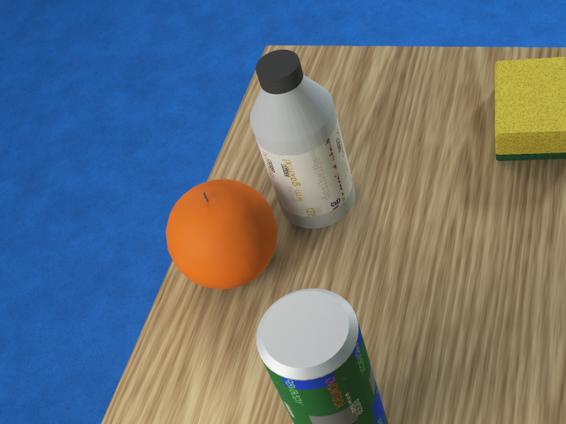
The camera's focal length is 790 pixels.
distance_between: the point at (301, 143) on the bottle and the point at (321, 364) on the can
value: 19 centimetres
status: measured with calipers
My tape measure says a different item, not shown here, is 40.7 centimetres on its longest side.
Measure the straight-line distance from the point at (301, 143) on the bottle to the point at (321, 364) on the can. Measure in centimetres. 19
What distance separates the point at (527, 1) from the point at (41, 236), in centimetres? 109.7
